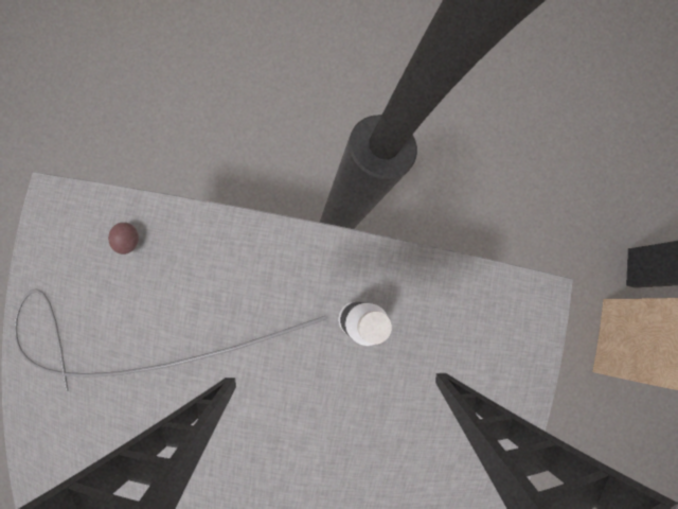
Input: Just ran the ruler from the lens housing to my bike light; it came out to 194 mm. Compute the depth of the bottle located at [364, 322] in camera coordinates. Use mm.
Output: 315 mm.
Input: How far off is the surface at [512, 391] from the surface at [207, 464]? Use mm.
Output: 428 mm.
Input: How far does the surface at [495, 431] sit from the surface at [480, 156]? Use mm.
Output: 1423 mm.
